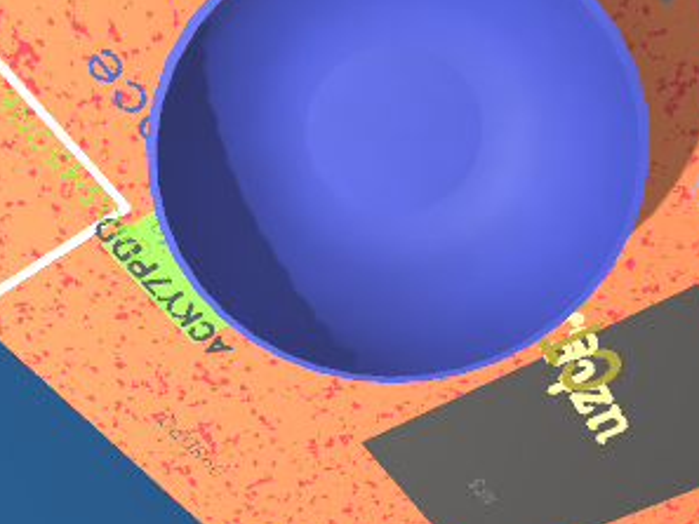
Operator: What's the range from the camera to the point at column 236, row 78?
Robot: 286 millimeters
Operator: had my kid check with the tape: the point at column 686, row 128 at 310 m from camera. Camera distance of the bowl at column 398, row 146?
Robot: 310 millimeters
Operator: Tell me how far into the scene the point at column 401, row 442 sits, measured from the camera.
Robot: 387 millimeters
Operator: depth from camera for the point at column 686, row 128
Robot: I think there's been a mix-up: it looks like 308 millimeters, not 310 m.
